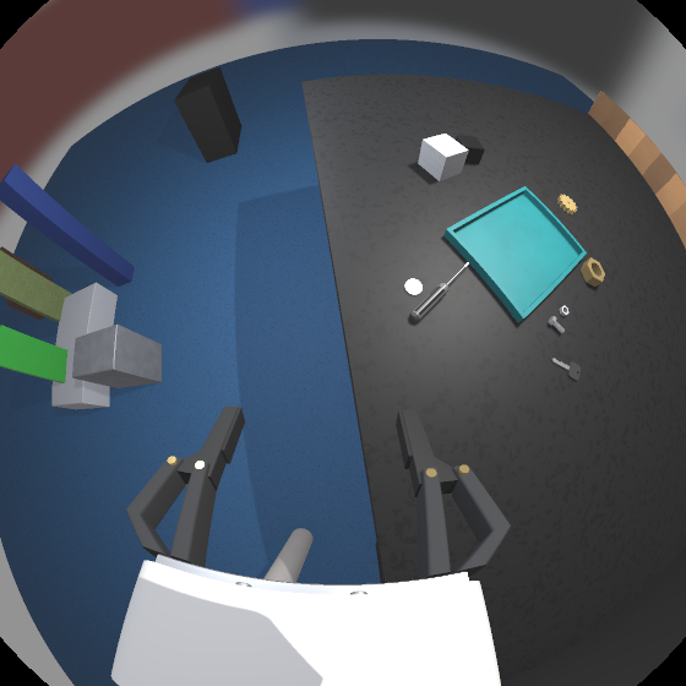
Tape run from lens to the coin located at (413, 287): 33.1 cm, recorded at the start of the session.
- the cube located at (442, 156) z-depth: 33.4 cm
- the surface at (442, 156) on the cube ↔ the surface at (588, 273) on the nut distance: 29.2 cm
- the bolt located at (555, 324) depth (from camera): 30.2 cm
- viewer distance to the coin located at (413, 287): 33.1 cm
